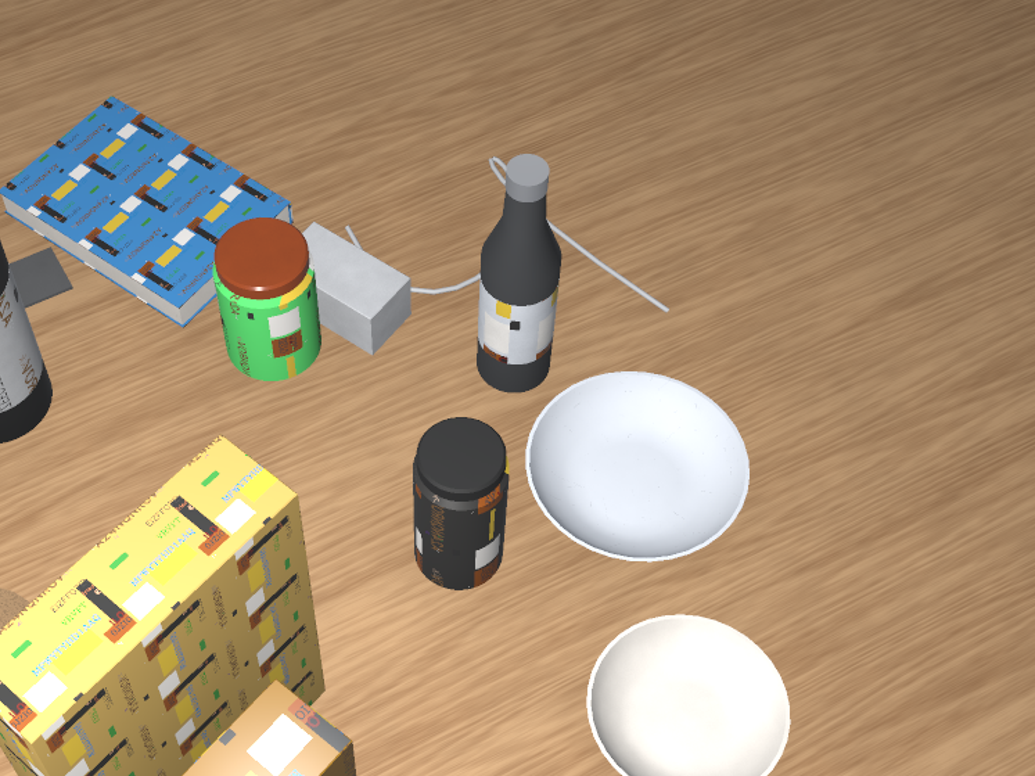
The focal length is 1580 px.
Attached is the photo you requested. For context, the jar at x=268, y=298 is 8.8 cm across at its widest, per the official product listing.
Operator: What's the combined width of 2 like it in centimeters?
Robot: It works out to 17.6 cm.
